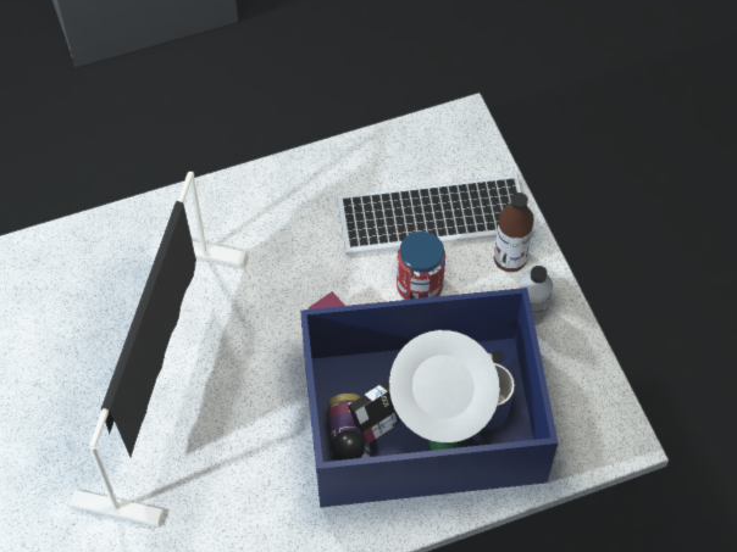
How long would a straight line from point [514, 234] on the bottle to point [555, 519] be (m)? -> 0.94 m
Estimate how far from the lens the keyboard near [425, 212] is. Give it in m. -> 2.85 m
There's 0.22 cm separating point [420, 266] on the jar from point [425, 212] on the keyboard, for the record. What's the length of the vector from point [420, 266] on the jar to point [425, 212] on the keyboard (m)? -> It looks closer to 0.22 m, so I'd double-check that 0.22 cm.
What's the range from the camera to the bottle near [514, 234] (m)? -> 2.69 m
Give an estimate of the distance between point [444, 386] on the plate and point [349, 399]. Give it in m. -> 0.17 m
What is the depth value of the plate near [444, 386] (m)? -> 2.55 m
